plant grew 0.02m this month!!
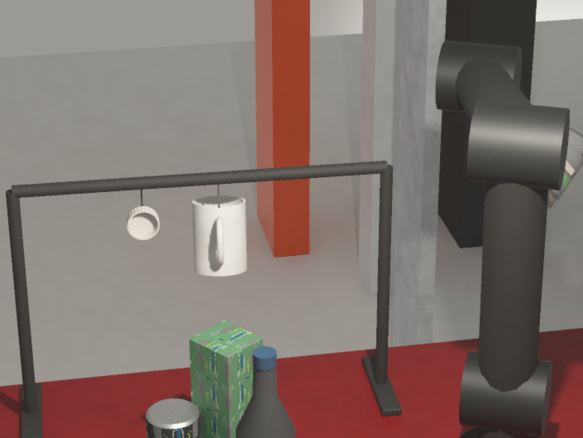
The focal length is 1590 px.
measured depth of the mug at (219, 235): 2.25m
